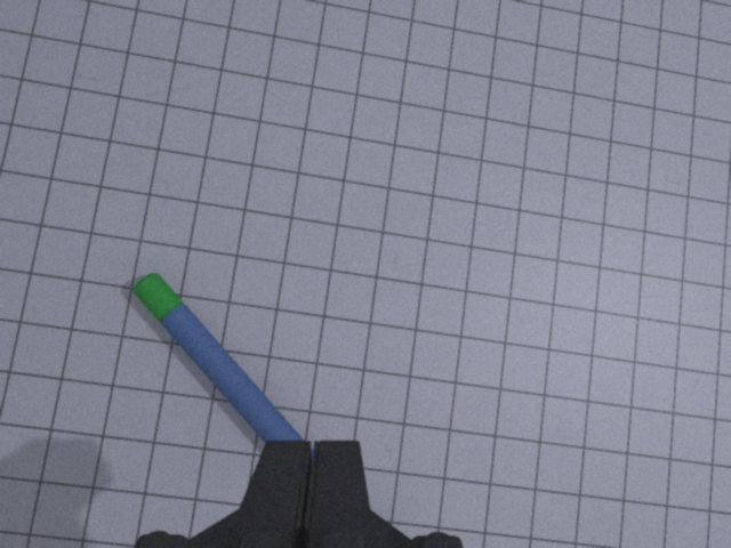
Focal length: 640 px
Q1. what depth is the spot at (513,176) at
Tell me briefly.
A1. Roughly 23.9cm.

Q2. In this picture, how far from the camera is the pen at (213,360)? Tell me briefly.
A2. Looks like 20.8cm.

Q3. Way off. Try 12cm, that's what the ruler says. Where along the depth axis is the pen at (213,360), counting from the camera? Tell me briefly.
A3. It's 12cm.

